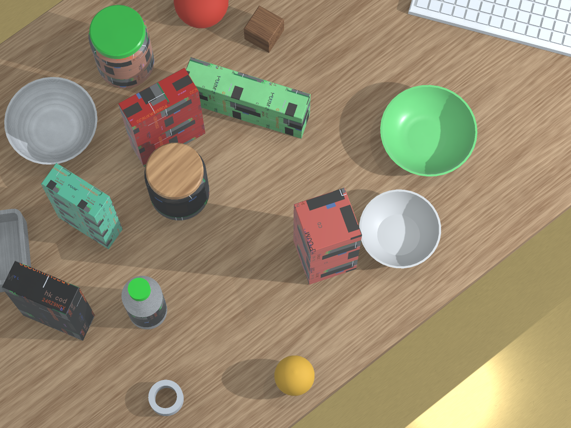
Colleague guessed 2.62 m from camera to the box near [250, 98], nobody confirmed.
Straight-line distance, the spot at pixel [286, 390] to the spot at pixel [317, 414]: 0.81 m.
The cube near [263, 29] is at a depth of 2.24 m.
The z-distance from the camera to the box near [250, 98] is 2.17 m.
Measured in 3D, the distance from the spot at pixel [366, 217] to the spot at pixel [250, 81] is 0.26 m.
